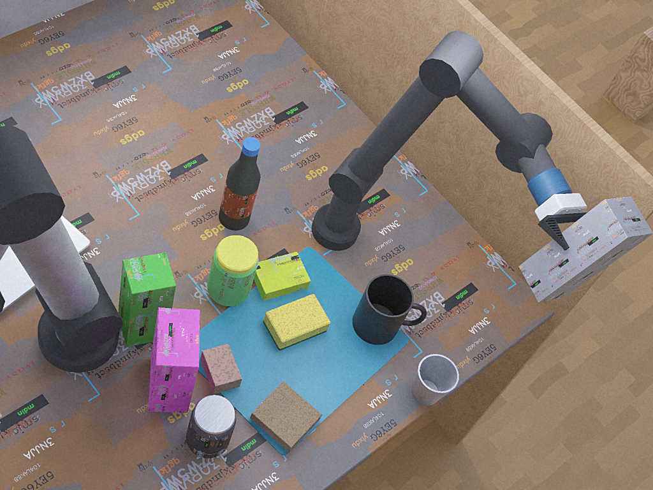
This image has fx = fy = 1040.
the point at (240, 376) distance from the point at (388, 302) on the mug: 33 cm.
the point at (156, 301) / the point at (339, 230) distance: 43 cm.
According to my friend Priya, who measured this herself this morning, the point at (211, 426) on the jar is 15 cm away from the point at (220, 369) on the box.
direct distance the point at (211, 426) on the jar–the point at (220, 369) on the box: 15 cm.
